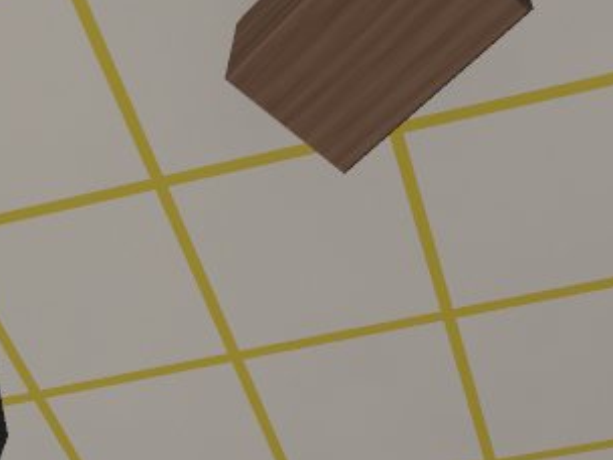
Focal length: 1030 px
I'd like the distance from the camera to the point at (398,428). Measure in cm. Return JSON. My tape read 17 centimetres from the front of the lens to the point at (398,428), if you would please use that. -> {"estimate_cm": 17}
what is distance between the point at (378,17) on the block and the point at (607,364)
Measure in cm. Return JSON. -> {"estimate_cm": 7.7}
